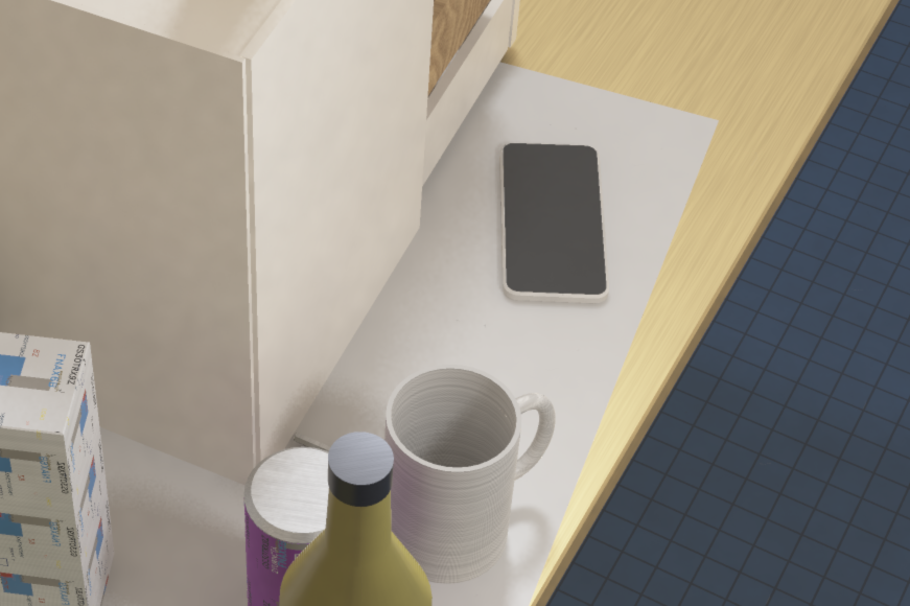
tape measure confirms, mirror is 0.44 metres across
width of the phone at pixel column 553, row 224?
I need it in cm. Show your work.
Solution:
Distance from the camera ≈ 141.7 cm
Edges: (502, 224), (604, 221)
Apparent size = √((604 − 502)² + (224 − 221)²) = 102 px
Focal length ≈ 2000 px
True size = distance from the camera × apparent size ÷ focal length = 141.7 × 102 ÷ 2000 = 7.2 cm
